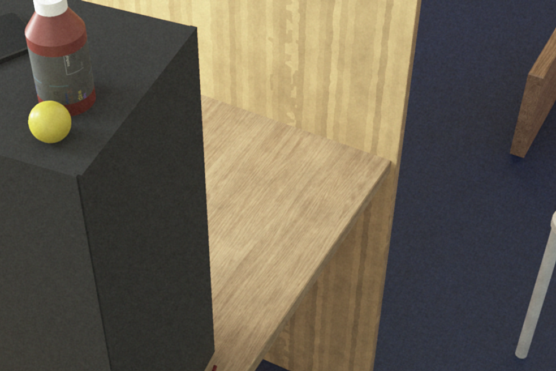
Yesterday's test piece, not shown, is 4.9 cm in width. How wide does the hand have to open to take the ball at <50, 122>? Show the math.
Distance from the camera ≈ 95.5 cm
Edges: (29, 122), (70, 122)
Apparent size = 70 - 29 = 41 px
Focal length ≈ 1020 px
Real size = distance from the camera · apparent size / focal length = 95.5 · 41 / 1020 = 3.8 cm
